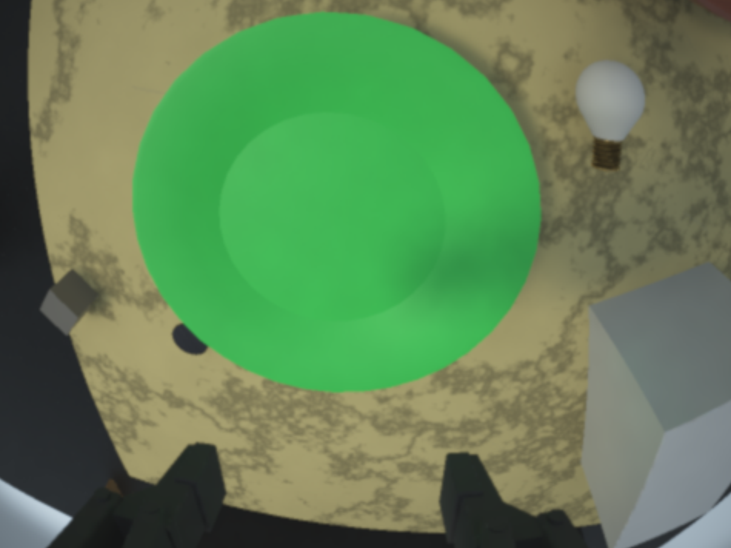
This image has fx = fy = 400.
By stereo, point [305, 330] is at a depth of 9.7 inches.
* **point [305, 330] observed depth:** 9.7 inches.
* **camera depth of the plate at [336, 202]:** 8.1 inches.
